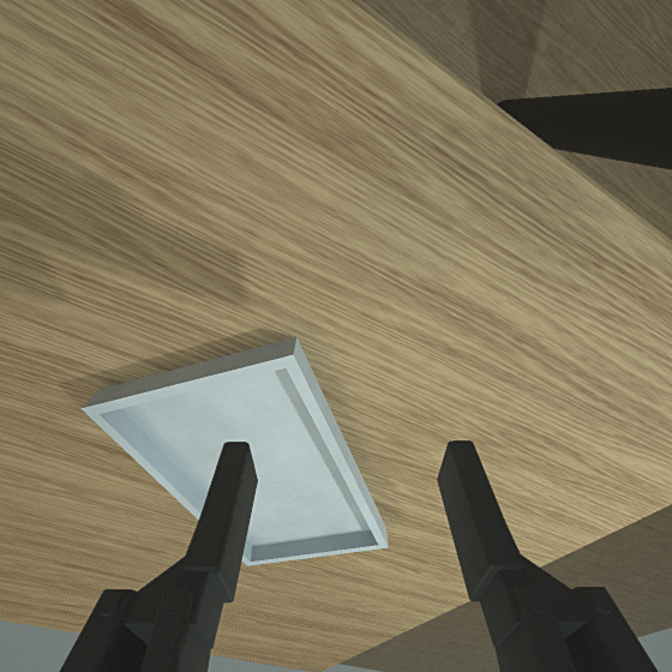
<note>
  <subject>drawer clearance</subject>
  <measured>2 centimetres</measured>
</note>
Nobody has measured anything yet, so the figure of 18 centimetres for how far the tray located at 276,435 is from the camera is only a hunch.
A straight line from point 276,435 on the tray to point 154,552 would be 24 centimetres long.
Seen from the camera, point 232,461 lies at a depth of 11 centimetres.
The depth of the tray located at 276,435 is 23 centimetres.
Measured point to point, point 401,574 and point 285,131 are 42 centimetres apart.
